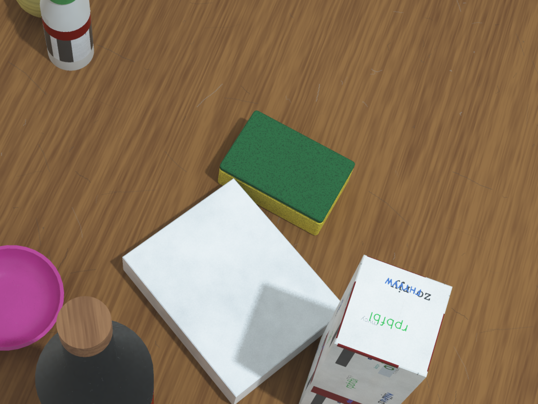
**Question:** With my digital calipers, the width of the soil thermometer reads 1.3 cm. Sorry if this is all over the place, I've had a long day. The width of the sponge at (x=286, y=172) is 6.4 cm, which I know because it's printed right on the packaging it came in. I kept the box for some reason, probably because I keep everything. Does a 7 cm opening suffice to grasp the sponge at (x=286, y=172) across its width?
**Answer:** yep

